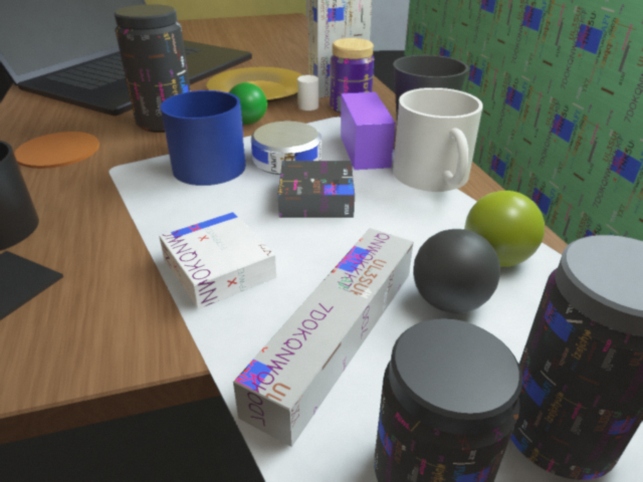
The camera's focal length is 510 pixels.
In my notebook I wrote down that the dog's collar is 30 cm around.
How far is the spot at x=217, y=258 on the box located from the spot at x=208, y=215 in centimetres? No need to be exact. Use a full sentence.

Between the spot at x=217, y=258 on the box and the spot at x=208, y=215, the distance is 11 cm.

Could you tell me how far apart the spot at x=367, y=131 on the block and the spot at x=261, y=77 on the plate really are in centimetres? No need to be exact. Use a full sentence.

As the crow flies, the spot at x=367, y=131 on the block to the spot at x=261, y=77 on the plate is 36 cm.

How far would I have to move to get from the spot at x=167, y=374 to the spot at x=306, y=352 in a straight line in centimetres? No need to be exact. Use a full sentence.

A straight line from the spot at x=167, y=374 to the spot at x=306, y=352 would be 11 cm long.

